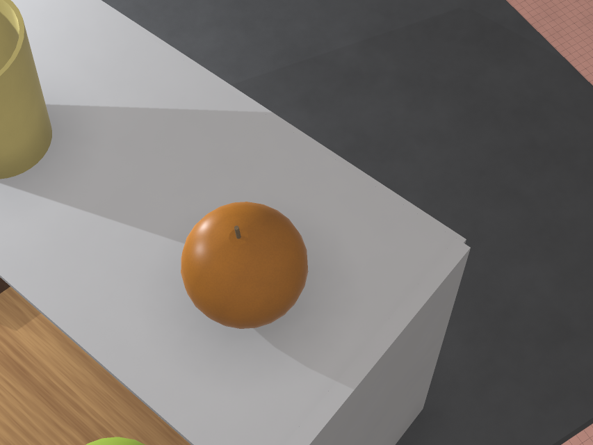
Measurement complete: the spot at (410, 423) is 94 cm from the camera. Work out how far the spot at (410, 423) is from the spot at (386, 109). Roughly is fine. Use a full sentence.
Taking depth into account, the spot at (410, 423) and the spot at (386, 109) are 46 cm apart.
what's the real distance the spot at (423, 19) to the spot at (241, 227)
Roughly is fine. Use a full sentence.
In the real scene, the spot at (423, 19) and the spot at (241, 227) are separated by 82 cm, point to point.
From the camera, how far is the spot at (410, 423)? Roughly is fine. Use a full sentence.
The depth of the spot at (410, 423) is 94 cm.
